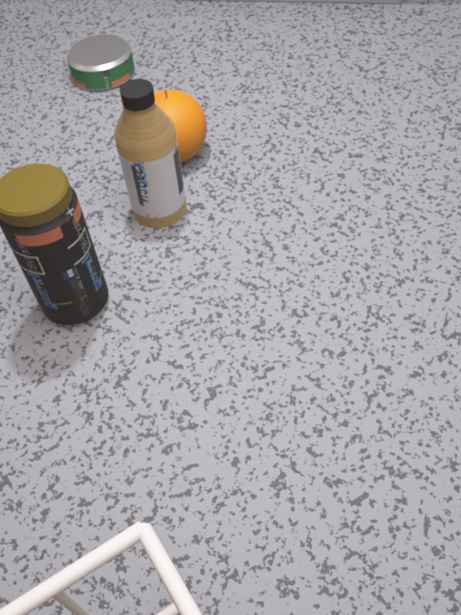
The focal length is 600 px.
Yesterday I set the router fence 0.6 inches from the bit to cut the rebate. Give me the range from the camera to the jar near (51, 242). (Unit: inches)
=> 18.6
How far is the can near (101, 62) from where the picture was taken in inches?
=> 30.4
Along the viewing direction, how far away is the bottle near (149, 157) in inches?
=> 22.1
